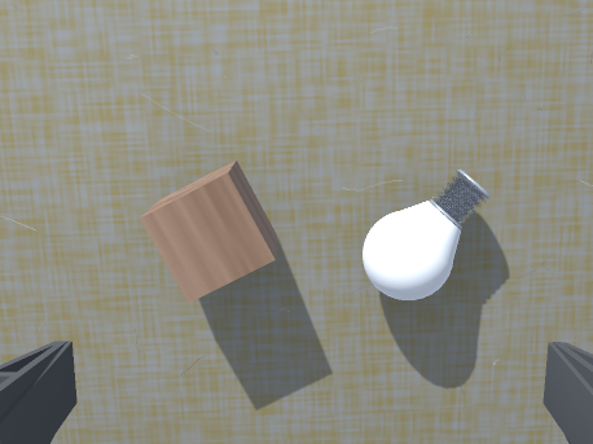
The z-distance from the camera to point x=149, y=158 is 275mm.
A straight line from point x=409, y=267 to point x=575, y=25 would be 116mm long.
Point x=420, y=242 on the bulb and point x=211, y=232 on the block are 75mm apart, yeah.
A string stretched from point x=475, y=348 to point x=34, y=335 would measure 186mm.
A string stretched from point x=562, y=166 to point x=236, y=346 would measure 154mm.
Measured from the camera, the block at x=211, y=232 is 243mm away.
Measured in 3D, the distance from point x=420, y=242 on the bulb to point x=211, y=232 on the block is 75mm.
